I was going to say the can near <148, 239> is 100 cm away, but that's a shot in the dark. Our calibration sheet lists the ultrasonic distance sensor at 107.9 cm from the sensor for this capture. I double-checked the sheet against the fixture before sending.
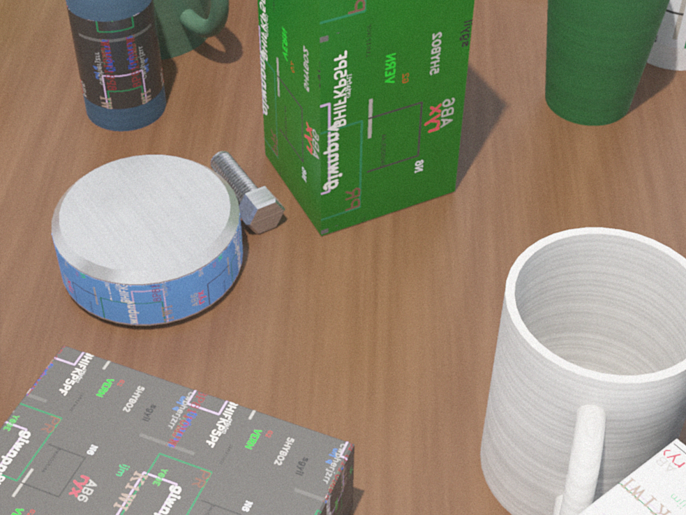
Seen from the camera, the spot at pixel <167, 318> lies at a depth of 52.4 cm.
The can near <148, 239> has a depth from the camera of 52 cm.
